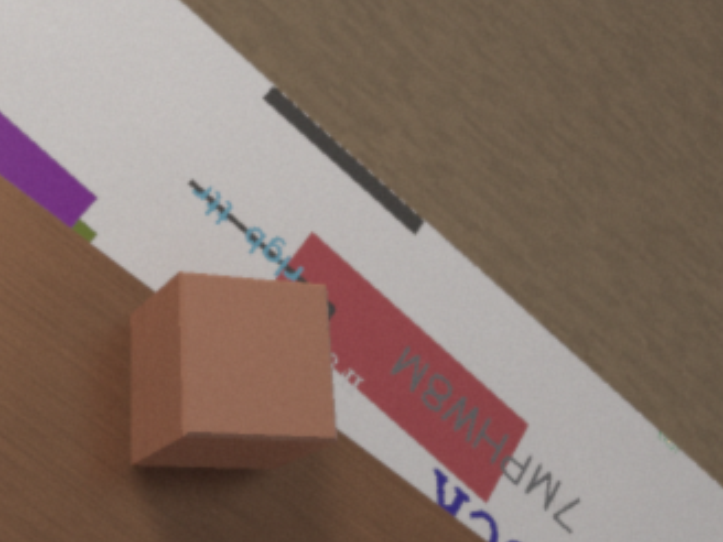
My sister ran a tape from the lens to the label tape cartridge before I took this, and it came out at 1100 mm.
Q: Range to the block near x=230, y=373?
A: 330 mm
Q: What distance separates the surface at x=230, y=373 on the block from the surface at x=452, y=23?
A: 1416 mm
